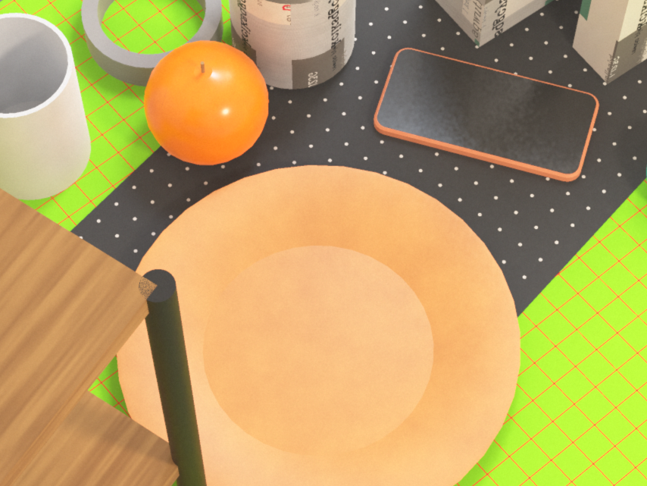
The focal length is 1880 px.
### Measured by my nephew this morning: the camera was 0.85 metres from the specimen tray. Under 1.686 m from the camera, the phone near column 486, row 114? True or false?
true

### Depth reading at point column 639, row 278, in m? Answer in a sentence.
The distance between the lens and point column 639, row 278 is 1.242 m.

